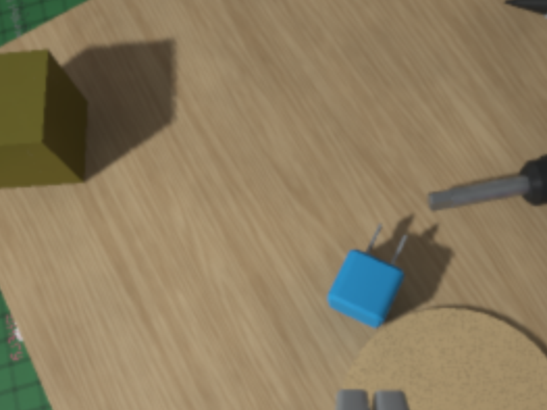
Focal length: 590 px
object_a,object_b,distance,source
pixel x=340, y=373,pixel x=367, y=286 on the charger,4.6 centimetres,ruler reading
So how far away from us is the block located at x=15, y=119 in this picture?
The block located at x=15, y=119 is at a depth of 27.6 centimetres.
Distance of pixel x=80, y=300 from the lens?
Pixel x=80, y=300 has a depth from the camera of 29.2 centimetres.
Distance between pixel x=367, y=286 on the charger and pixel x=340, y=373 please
The straight-line distance between pixel x=367, y=286 on the charger and pixel x=340, y=373 is 4.6 centimetres.
